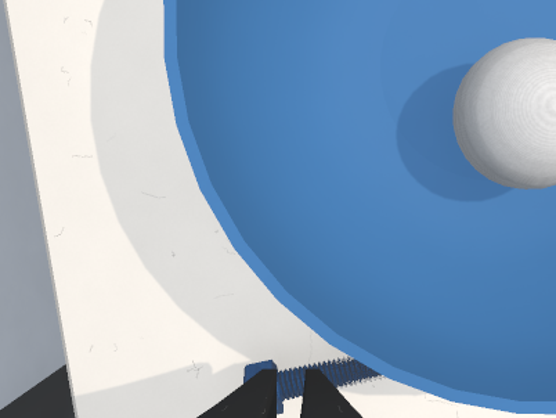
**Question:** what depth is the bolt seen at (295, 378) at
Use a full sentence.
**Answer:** The camera is separated from the bolt seen at (295, 378) by 0.192 m.

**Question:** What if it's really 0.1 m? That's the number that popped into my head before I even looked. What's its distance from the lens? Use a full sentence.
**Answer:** The distance from the camera to the bolt seen at (295, 378) is 0.192 m.

